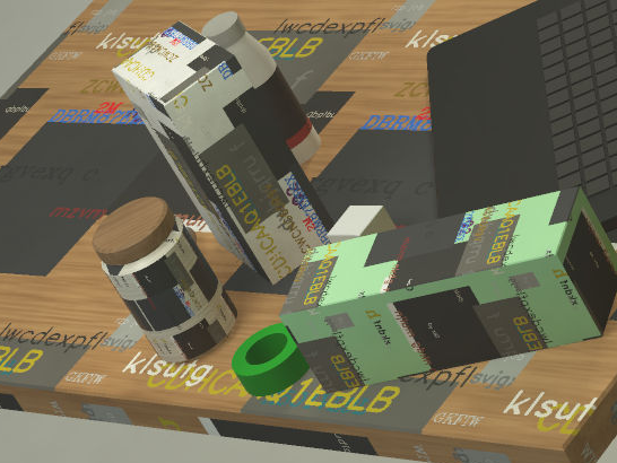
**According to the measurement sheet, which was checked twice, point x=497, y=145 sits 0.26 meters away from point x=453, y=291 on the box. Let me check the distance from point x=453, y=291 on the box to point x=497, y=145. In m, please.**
It comes to 0.26 meters.

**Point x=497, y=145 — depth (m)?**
It's 2.46 meters away.

